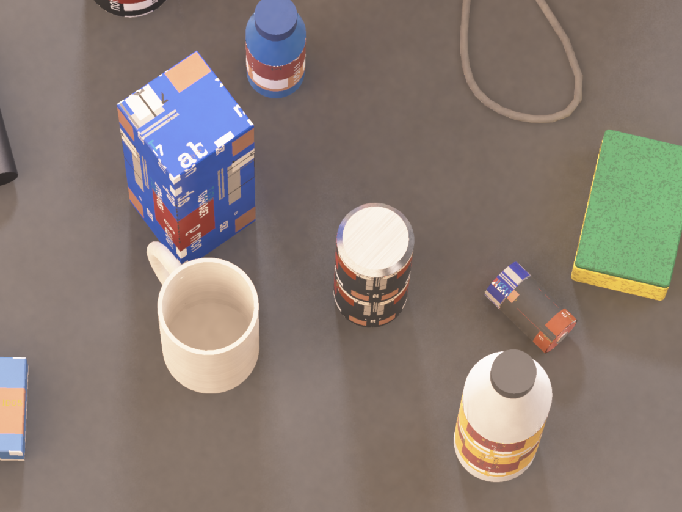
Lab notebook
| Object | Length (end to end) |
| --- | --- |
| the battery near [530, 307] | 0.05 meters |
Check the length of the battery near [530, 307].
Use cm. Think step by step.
Actual size = 5.0 cm (from the question)
No estimate is needed, so the answer is 5.0 cm.
